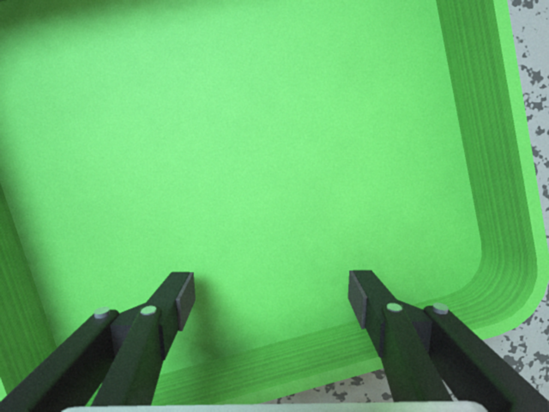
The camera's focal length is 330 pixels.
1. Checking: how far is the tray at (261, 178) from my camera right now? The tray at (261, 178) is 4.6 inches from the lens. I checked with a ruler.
4.6 inches
